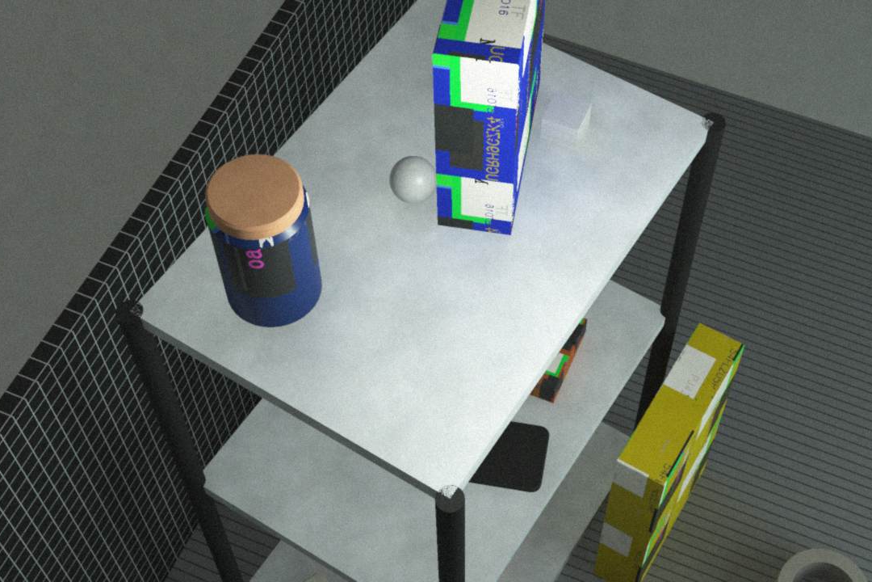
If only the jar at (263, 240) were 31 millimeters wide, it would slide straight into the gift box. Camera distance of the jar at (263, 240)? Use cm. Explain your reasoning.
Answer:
Real size: about 7.3 cm
Edge pixels: (216, 253), (312, 227)
Apparent size = sqrt((312 - 216)^2 + (253 - 227)^2) = 99 px
Focal length: about 1360 px
Depth = focal length * real size / apparent size = 1360 * 7.3 / 99 = 100.3 cm
